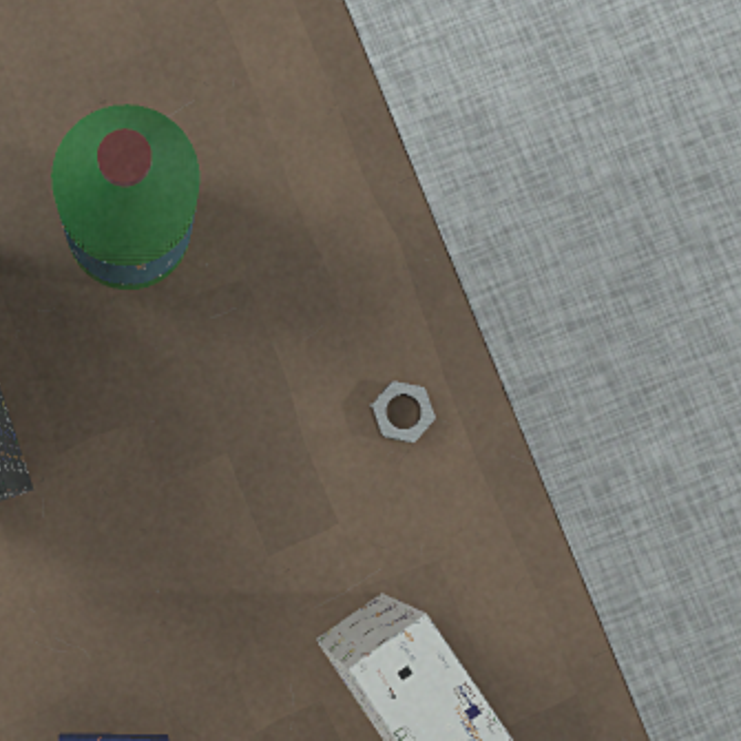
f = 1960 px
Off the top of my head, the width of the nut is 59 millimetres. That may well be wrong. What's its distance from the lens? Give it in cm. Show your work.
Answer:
Real size: about 4.4 cm
Edge pixels: (370, 405), (433, 418)
Size in pixels = sqrt((433 - 370)^2 + (418 - 405)^2) = 64 px
Distance = focal length * real size / size in pixels = 1960 * 4.4 / 64 = 134.8 cm
